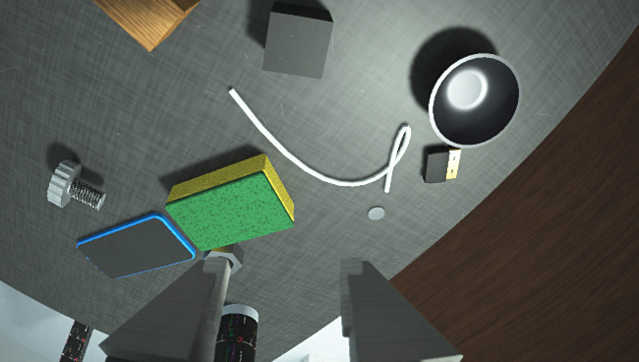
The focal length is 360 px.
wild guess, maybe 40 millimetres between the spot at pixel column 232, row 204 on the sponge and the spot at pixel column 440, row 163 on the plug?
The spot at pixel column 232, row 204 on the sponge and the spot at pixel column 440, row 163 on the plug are 191 millimetres apart.
